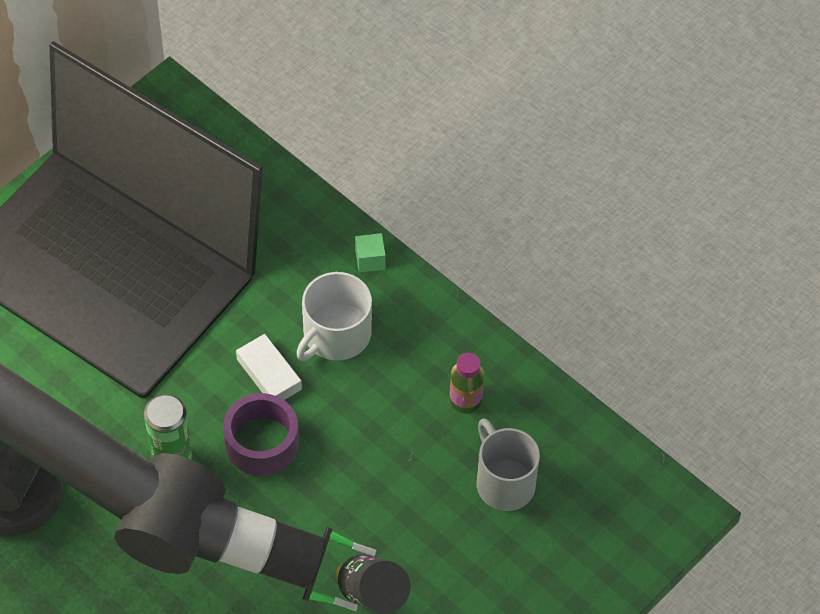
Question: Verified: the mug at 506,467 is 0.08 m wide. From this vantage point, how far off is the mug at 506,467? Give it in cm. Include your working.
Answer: Real size ≈ 8.0 cm (your figure)
Edge pixels: (478, 464), (537, 466)
Size in the image = √((537 - 478)² + (466 - 464)²) = 59 px
Focal length ≈ 2290 px
Distance = focal length × real size / size in the image = 2290 × 8.0 / 59 = 310.5 cm
